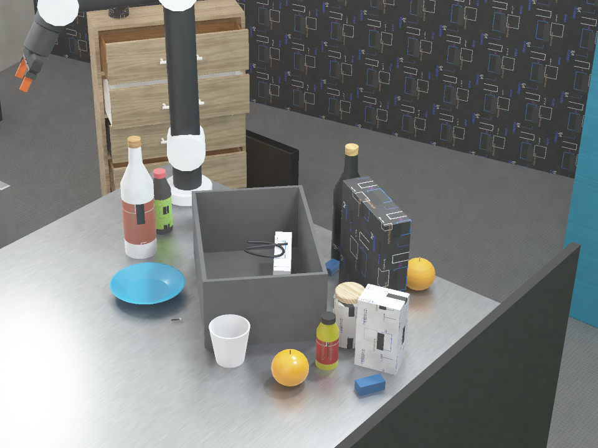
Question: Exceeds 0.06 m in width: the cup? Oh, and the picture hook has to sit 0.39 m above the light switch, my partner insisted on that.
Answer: Yes

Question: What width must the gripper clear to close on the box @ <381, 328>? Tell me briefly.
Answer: Around 0.1 m across.

